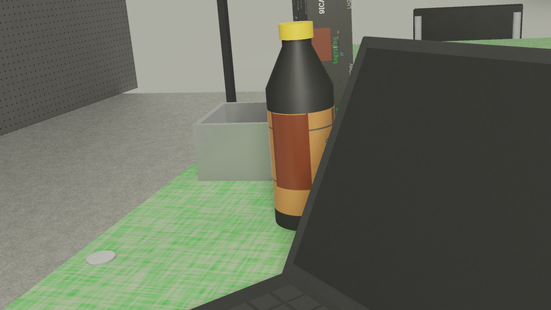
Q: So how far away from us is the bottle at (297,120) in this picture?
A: 0.517m
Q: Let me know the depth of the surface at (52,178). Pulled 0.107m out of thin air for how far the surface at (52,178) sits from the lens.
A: 3.442m
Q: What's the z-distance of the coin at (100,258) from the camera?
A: 0.52m
